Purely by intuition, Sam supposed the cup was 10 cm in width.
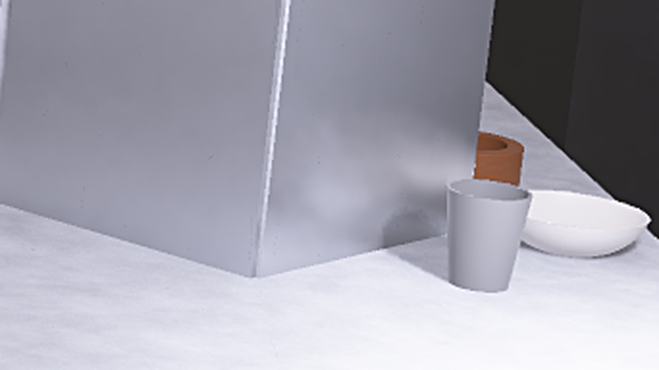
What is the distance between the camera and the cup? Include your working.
Real size ≈ 6.0 cm
Opposite edges: (448, 236), (521, 236)
Size in the image = 521 - 448 = 73 px
Focal length ≈ 3080 px
Depth = focal length × real size / size in the image = 3080 × 6.0 / 73 = 253.2 cm
